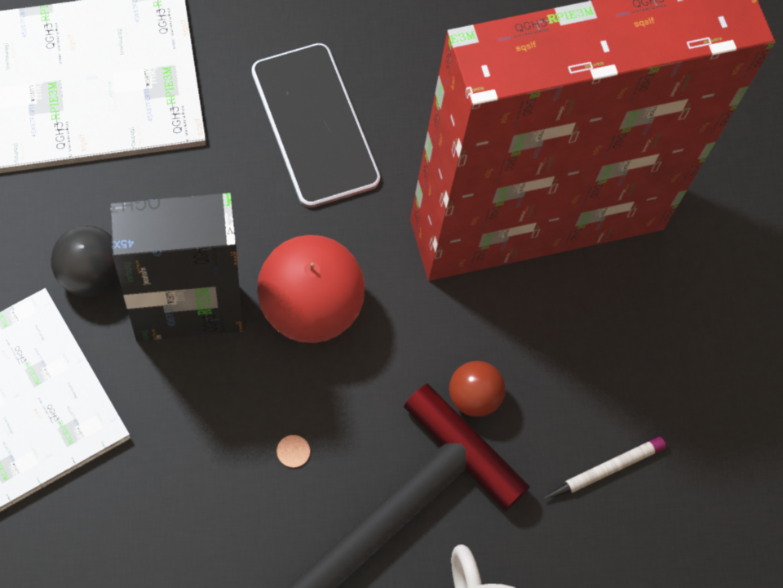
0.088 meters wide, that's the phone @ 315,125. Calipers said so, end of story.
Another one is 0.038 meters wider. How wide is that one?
0.126 meters
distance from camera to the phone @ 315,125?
1.494 meters
